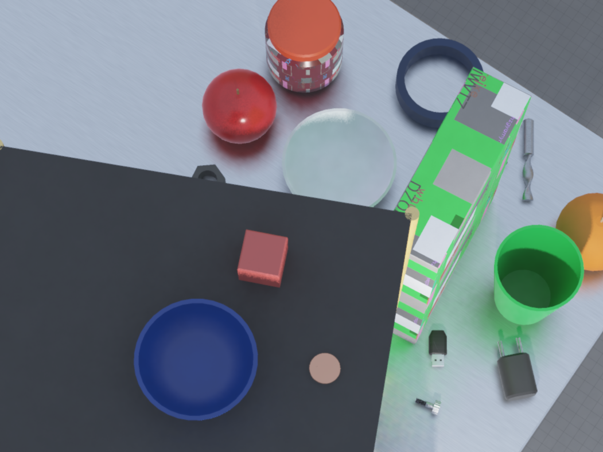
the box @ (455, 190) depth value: 1337 millimeters
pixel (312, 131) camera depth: 1647 millimeters
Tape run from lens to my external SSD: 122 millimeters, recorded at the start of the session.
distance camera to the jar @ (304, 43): 1591 millimeters
